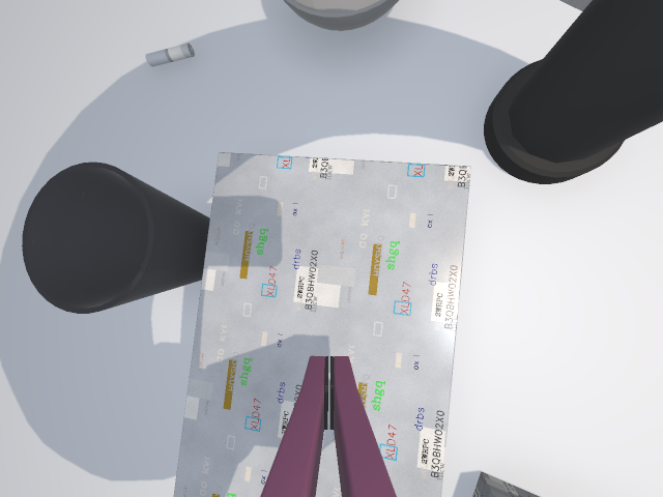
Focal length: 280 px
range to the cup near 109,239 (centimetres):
20.6
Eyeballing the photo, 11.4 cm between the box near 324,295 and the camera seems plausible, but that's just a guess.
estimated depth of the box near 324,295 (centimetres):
18.1
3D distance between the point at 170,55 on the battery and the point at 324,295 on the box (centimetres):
26.8
